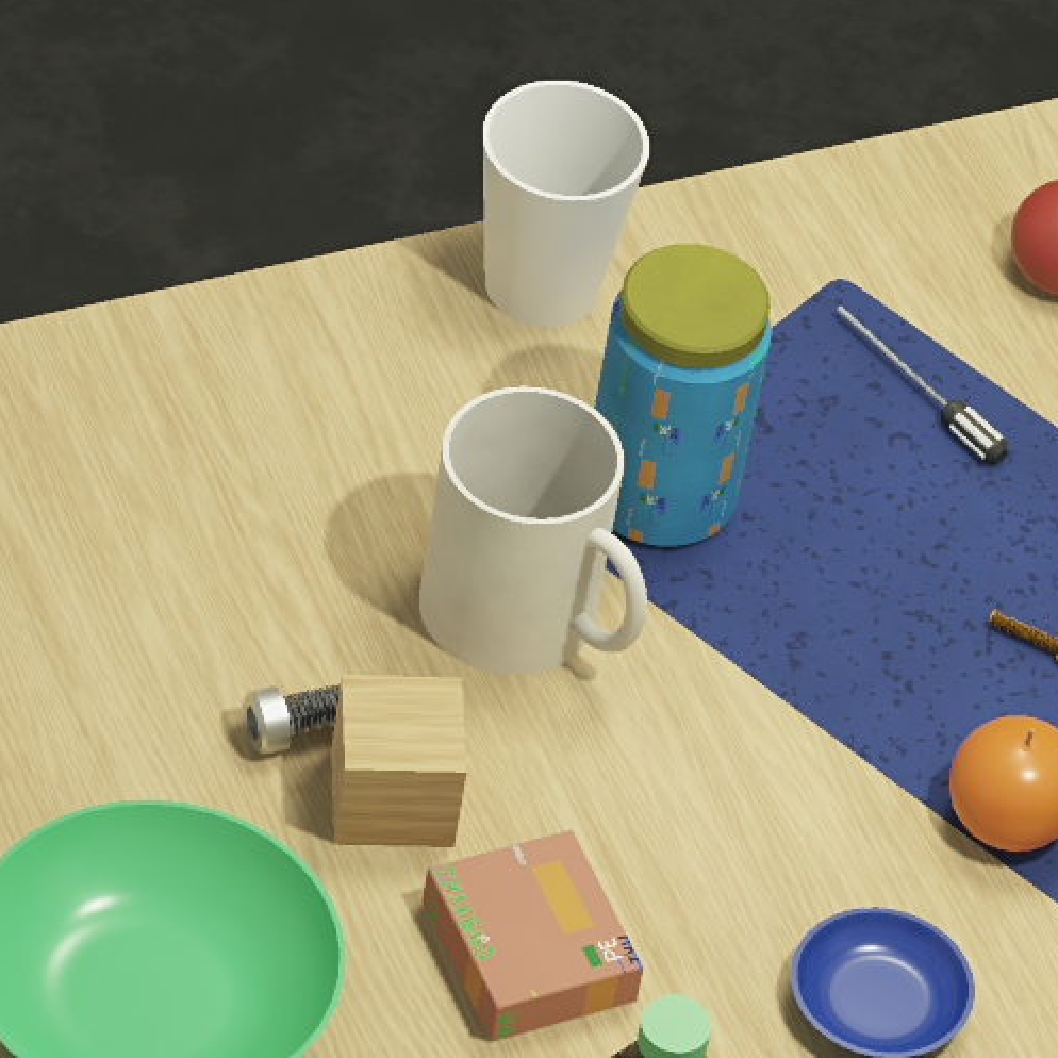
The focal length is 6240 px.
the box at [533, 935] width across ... 0.08 metres.
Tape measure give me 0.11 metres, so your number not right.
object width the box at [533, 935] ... 0.11 metres.
